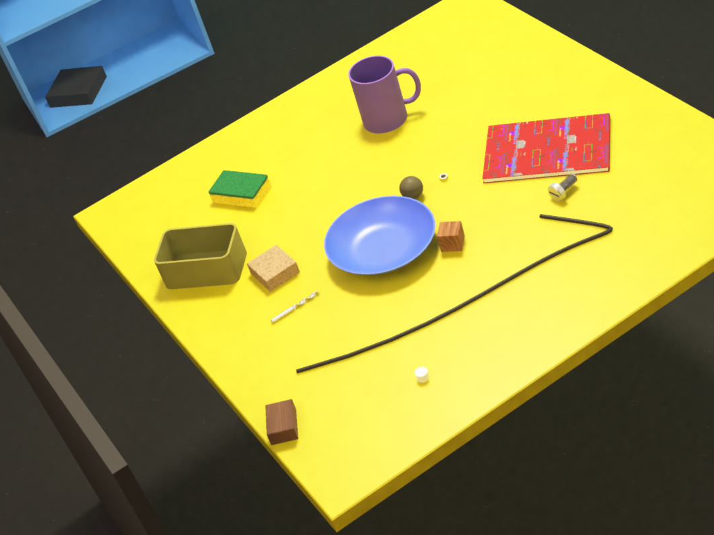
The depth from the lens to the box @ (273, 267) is 2.2 metres.
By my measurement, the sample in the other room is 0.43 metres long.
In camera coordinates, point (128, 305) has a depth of 3.3 metres.
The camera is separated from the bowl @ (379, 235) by 2.22 metres.
